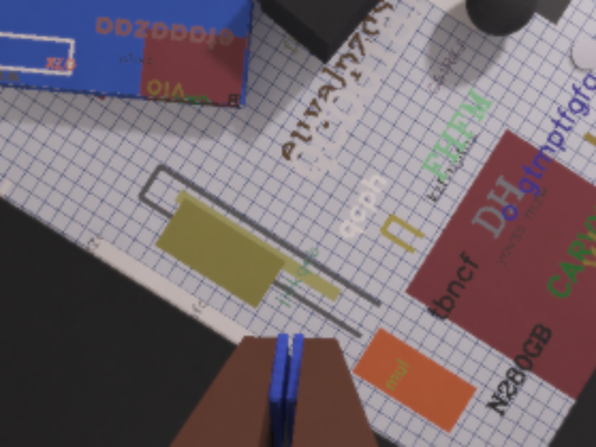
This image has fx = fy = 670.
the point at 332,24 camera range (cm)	34
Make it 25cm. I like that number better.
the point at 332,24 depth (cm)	34
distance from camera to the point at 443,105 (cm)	39
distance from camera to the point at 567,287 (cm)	39
